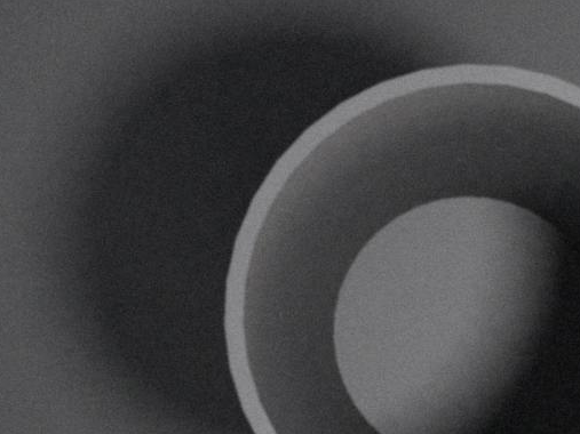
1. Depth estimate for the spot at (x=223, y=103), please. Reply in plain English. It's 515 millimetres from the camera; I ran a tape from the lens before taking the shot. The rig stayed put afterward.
The camera sees the spot at (x=223, y=103) at a depth of 515 millimetres.
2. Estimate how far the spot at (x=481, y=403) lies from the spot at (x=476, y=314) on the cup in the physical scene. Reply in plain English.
The Euclidean distance from the spot at (x=476, y=314) on the cup to the spot at (x=481, y=403) measures 14 millimetres.
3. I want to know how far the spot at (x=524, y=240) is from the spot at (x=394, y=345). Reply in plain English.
The straight-line distance between the spot at (x=524, y=240) and the spot at (x=394, y=345) is 26 millimetres.
